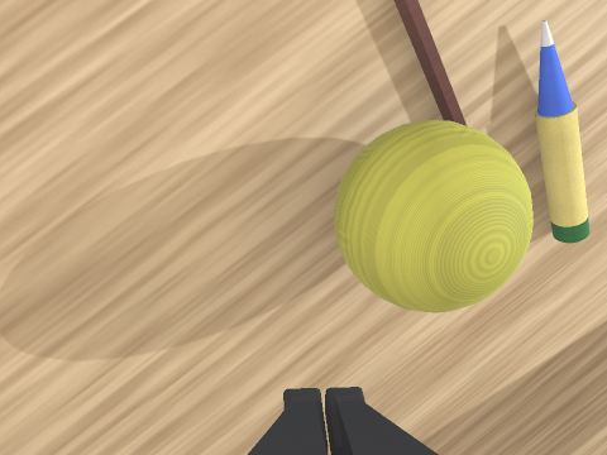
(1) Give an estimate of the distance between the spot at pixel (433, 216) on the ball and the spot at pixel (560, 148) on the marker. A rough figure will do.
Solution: roughly 10 cm
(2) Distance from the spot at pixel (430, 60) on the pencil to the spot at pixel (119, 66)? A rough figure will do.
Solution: roughly 11 cm
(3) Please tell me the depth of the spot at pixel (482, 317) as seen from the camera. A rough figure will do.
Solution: roughly 28 cm
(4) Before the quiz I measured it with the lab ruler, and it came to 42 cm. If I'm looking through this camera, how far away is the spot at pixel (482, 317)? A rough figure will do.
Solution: 42 cm
